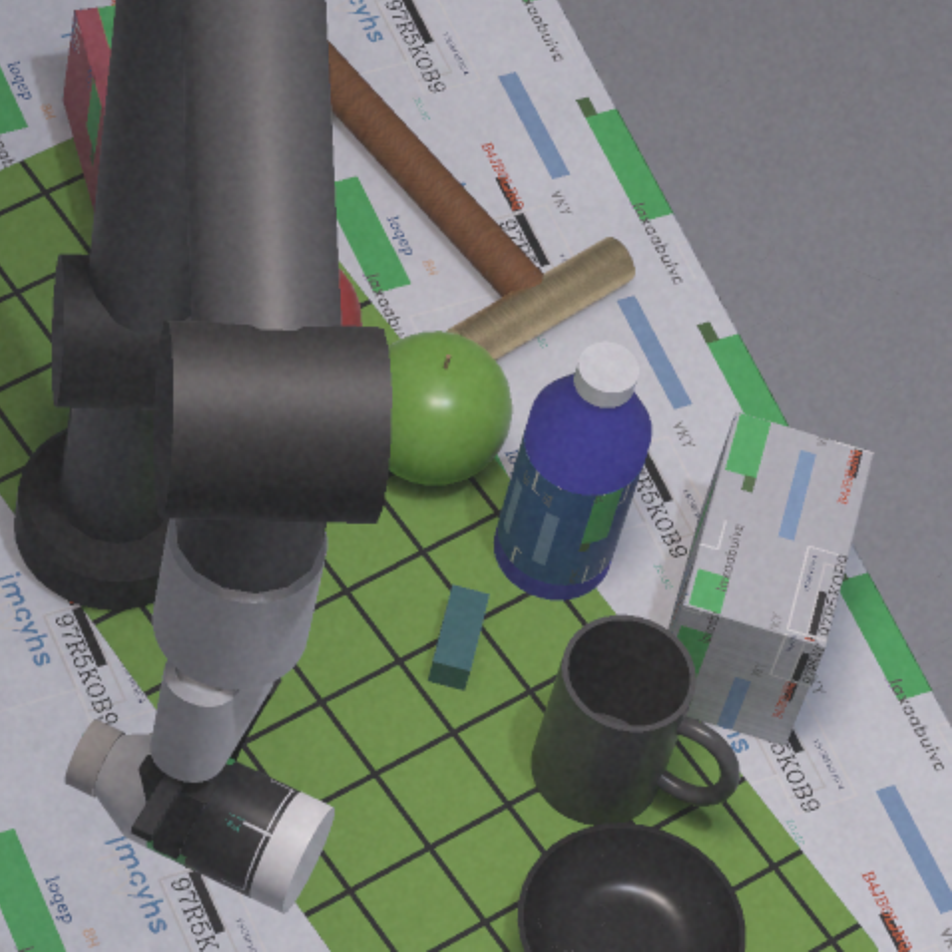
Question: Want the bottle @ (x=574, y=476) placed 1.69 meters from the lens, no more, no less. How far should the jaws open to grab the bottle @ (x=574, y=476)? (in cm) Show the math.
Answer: Depth ≈ 233.5 cm
Endpoints: (519, 453), (634, 487)
Span in the image = sqrt((634 - 519)^2 + (487 - 453)^2) = 120 px
Focal length ≈ 4710 px
Physical span = depth * span in the image / focal length = 233.5 * 120 / 4710 = 5.9 cm
